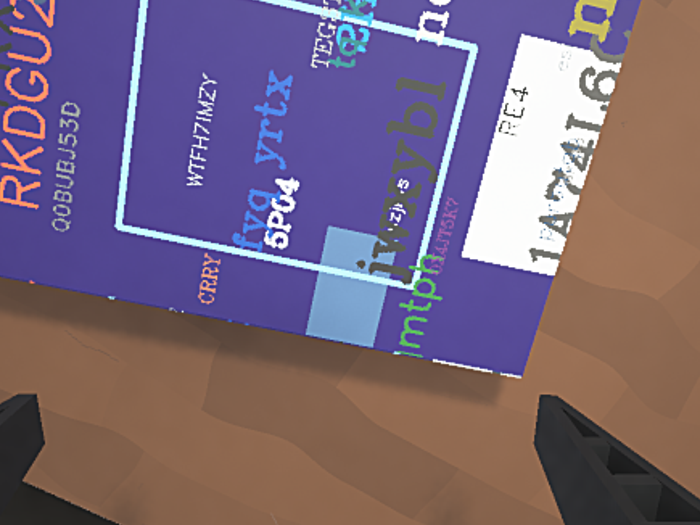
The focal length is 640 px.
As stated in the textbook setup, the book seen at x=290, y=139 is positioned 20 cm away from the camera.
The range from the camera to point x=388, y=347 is 22 cm.
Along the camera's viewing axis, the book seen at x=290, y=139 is 20 cm out.
